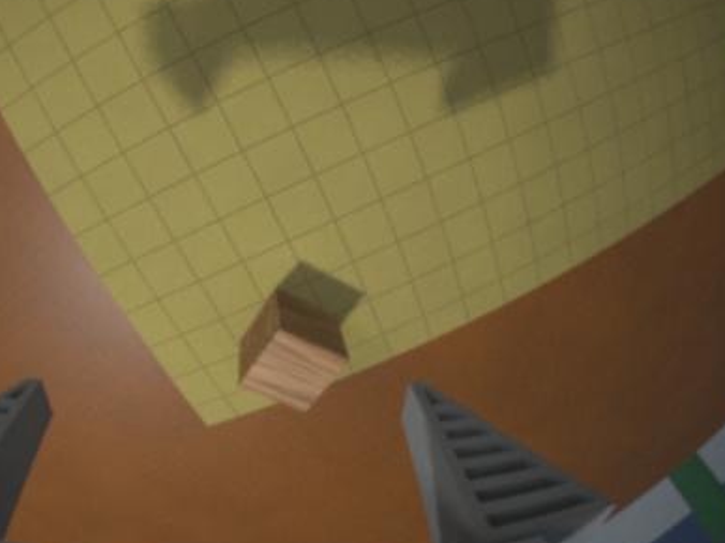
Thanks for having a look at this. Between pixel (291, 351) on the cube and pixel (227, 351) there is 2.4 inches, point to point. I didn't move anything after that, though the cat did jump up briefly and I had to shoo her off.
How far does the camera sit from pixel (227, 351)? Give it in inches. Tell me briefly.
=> Depth: 10.3 inches.
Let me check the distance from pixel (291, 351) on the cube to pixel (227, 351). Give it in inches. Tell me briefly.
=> 2.4 inches
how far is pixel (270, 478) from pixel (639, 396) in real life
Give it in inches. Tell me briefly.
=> I get 13.7 inches.
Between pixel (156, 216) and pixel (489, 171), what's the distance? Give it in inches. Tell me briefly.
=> 7.1 inches
